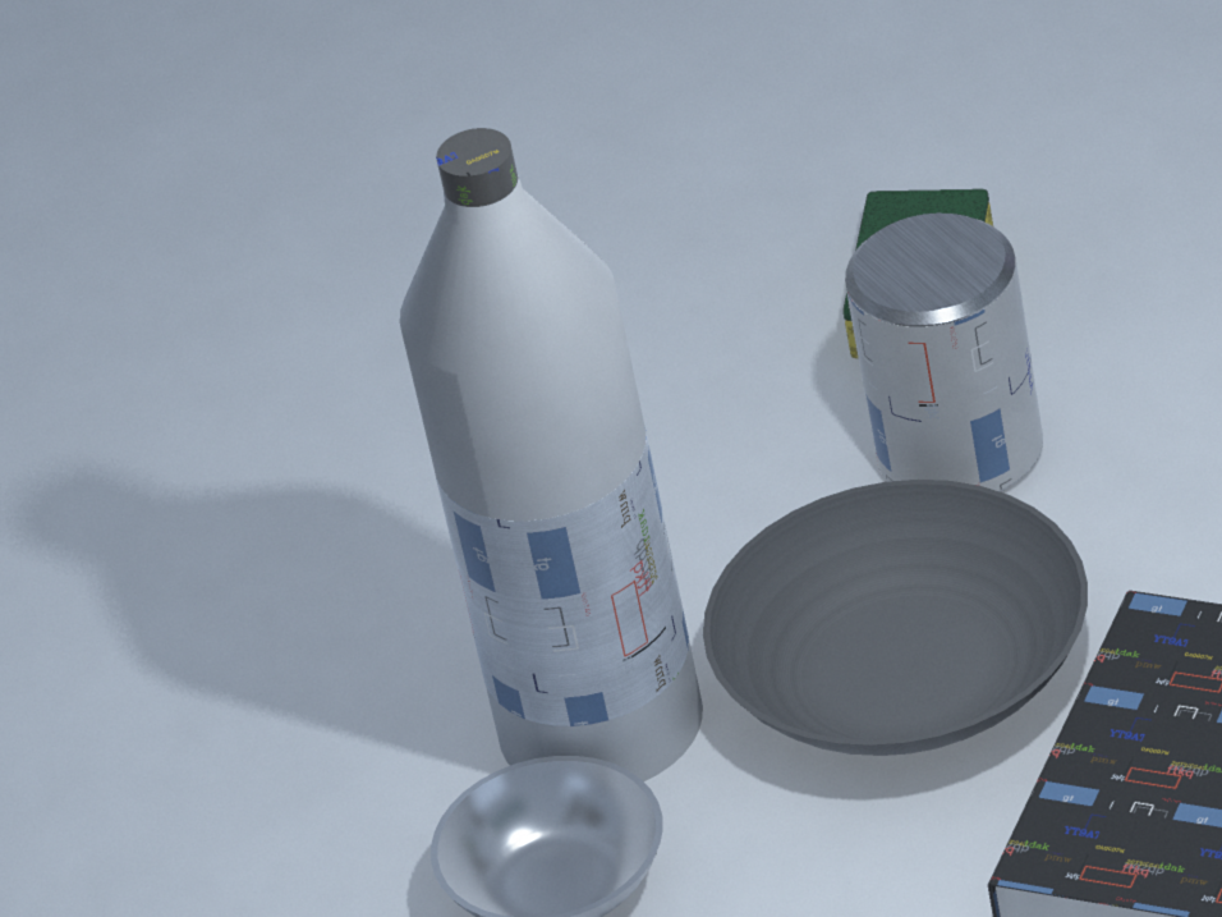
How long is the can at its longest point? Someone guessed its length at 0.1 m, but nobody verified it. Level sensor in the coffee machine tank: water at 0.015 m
~0.12 m
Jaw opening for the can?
~0.07 m
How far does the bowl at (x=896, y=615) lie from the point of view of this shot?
~2.71 m
